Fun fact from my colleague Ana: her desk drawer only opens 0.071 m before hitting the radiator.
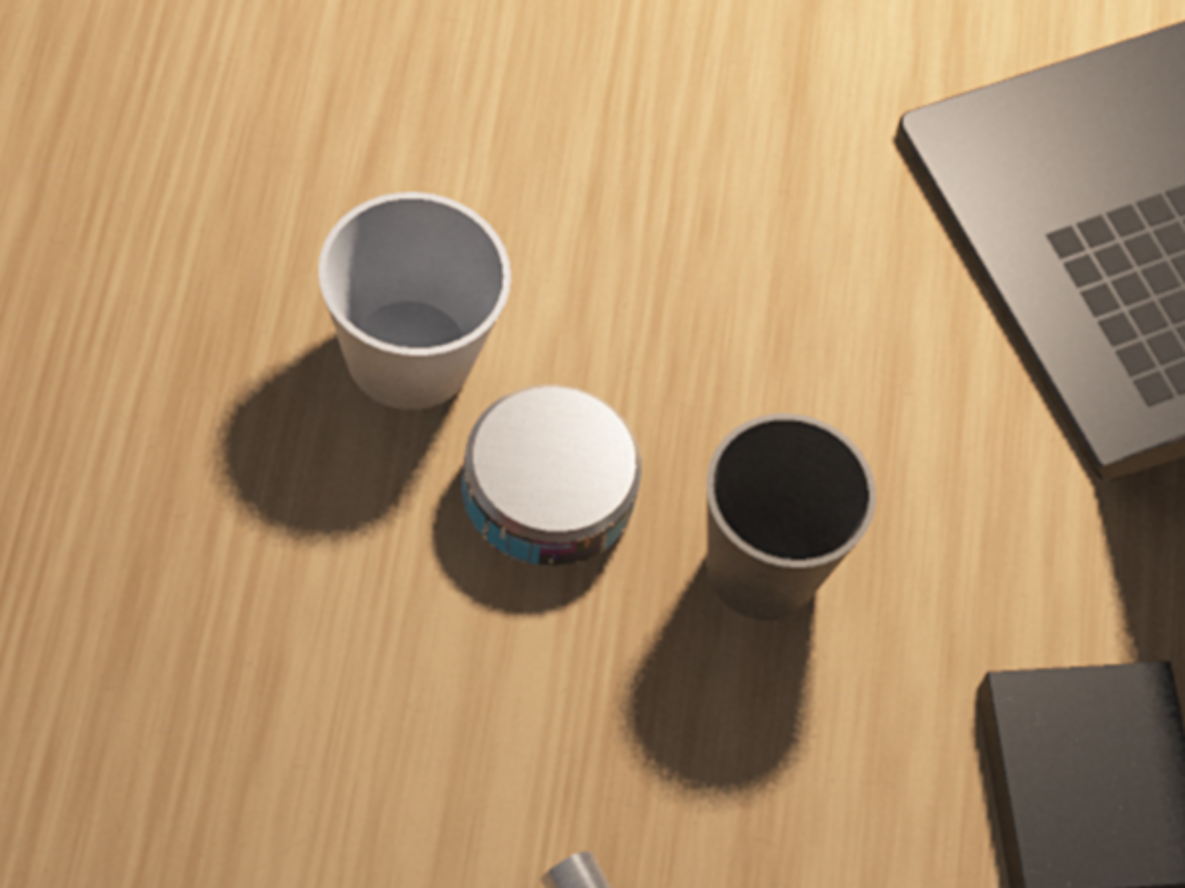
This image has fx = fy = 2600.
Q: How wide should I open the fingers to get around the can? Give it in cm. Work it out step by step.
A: Depth ≈ 123.9 cm
Opposite edges: (465, 464), (638, 485)
Size in pixels = √((638 - 465)² + (485 - 464)²) = 174 px
Real size = depth × size in pixels / focal length = 123.9 × 174 / 2600 = 8.3 cm
